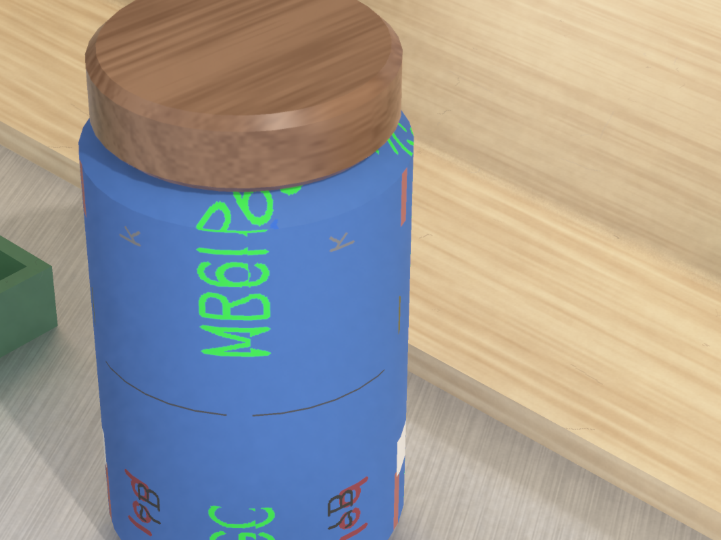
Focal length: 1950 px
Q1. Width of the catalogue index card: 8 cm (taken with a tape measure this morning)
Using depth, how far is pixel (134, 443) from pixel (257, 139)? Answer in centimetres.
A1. 7.5 cm.

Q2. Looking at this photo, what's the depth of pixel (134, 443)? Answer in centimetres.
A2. 37 cm.

